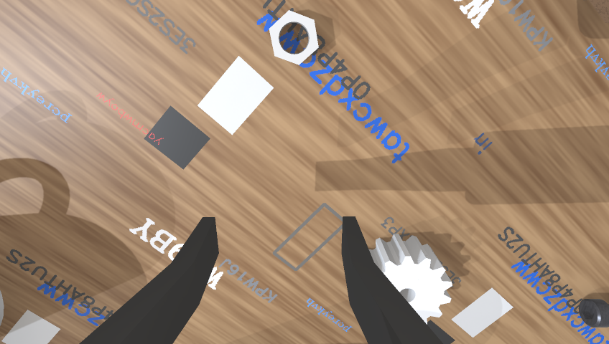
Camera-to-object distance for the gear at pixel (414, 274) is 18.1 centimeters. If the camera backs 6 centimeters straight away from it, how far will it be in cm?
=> 24.1 centimeters.
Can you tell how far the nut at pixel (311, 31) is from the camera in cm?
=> 15.3 centimeters.
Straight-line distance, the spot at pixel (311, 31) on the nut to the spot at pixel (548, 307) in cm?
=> 21 centimeters.
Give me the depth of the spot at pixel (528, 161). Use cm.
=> 18.6 centimeters.
